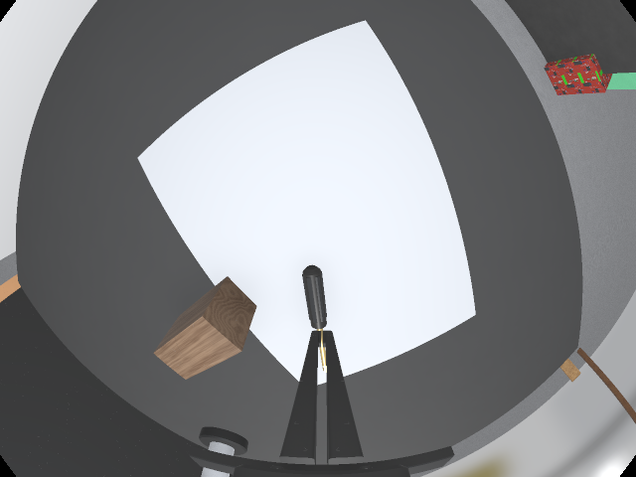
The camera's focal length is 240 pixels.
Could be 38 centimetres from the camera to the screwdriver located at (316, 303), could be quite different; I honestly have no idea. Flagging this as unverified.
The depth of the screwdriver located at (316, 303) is 17.8 centimetres.
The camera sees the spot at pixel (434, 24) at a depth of 11.7 centimetres.
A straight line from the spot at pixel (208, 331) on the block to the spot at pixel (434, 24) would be 28.2 centimetres long.
